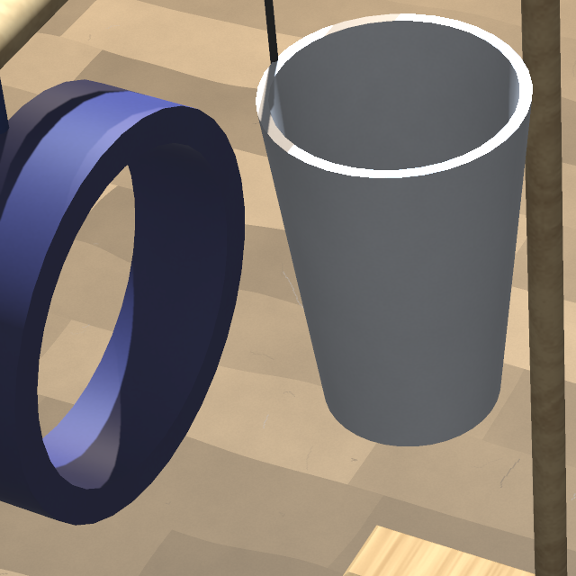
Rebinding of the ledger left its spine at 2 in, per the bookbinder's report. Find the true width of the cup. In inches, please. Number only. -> 2.3
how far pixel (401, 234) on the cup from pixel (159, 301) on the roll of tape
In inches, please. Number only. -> 2.4
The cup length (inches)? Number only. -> 4.3
